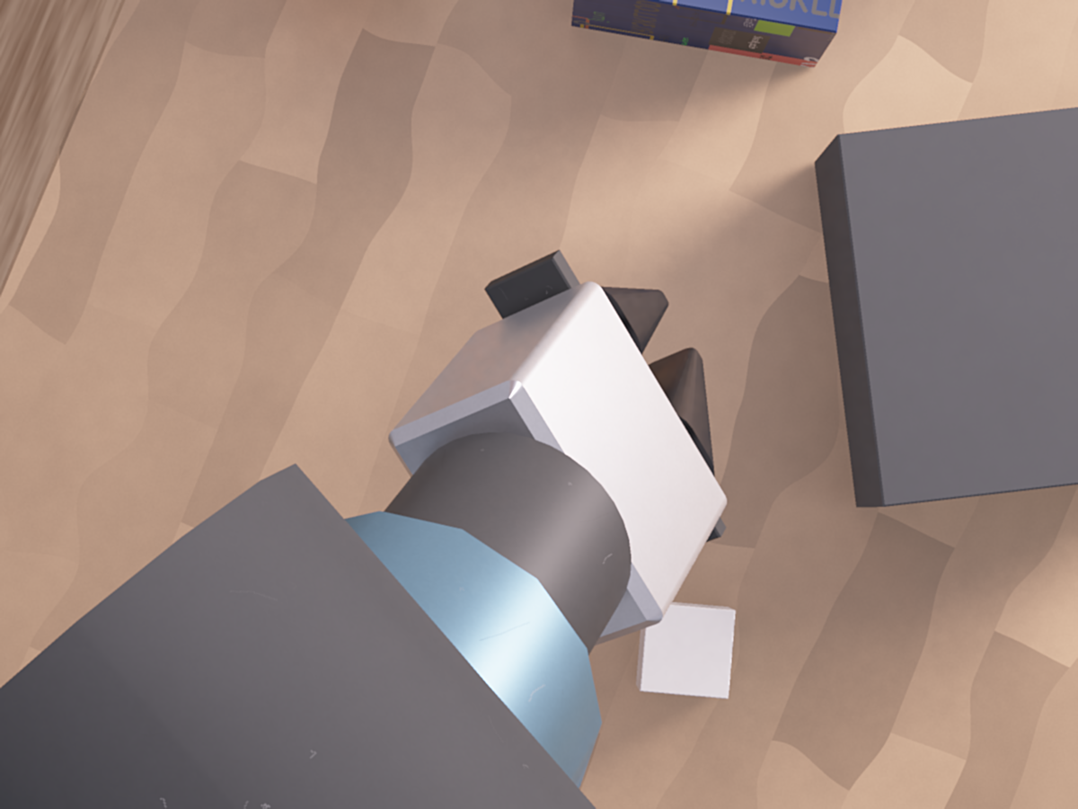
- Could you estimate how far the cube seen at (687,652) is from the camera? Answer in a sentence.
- The camera sees the cube seen at (687,652) at a depth of 95.1 cm.
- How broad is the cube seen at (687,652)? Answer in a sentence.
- The physical width of the cube seen at (687,652) comes out to 3.8 cm.
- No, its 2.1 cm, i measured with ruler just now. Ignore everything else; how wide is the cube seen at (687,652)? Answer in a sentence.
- The width of the cube seen at (687,652) is 2.1 cm.
